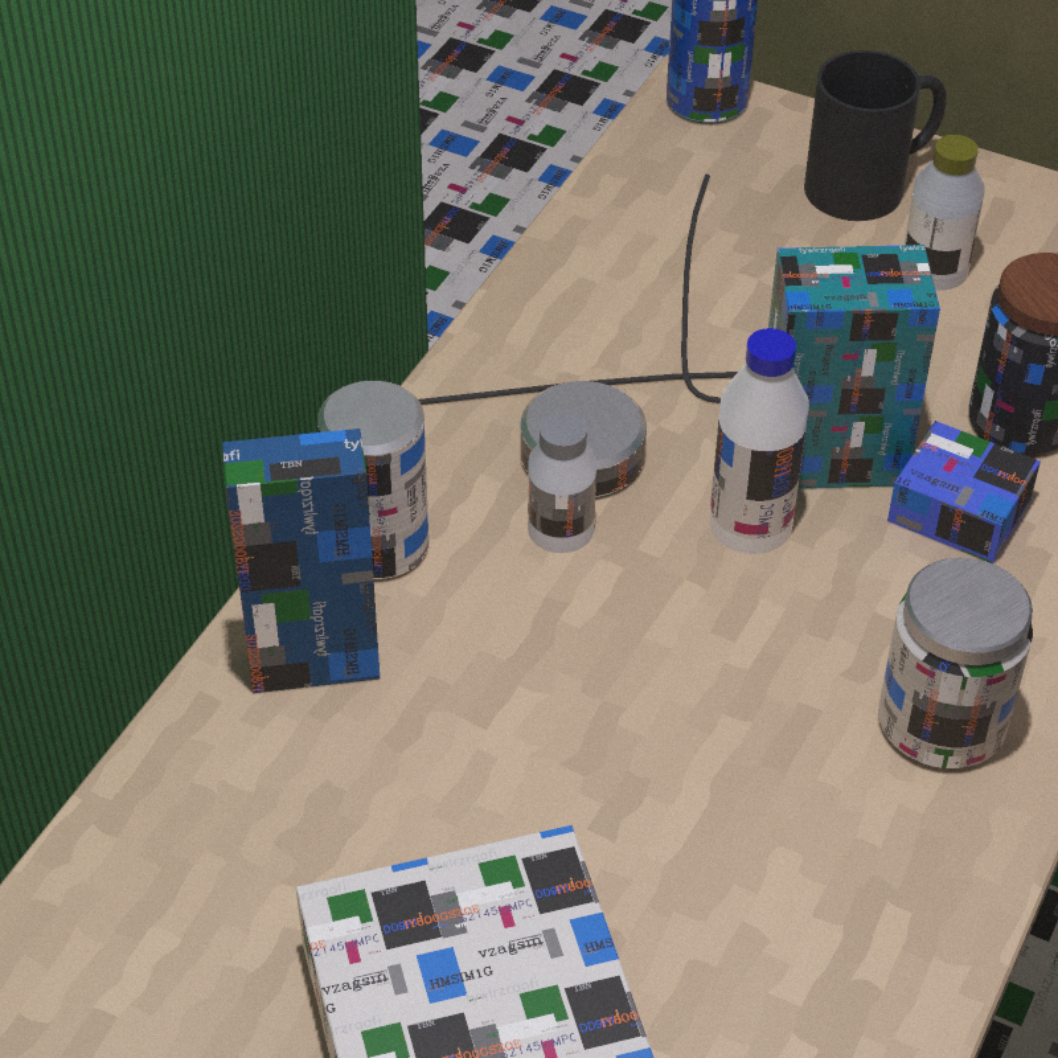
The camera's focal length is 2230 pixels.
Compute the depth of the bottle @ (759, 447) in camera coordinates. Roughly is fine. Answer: 1.4 metres
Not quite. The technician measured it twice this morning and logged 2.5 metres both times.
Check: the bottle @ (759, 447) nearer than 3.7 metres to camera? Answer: yes
